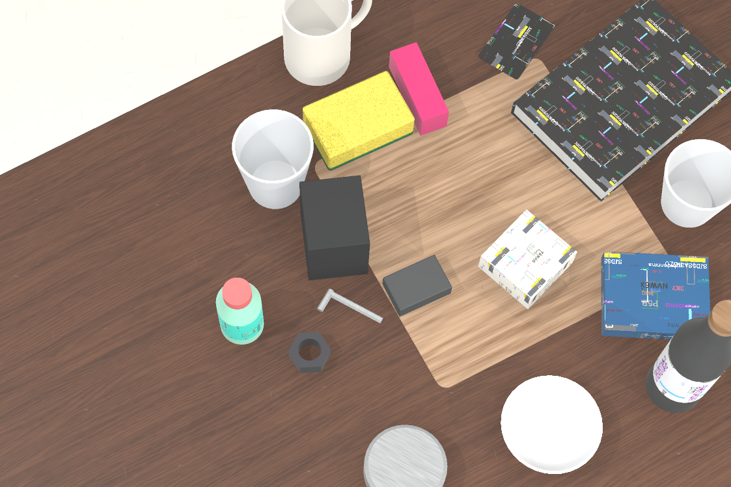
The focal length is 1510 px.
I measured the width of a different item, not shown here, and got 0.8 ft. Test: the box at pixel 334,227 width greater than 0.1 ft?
yep

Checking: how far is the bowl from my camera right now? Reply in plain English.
5.2 ft from the camera.

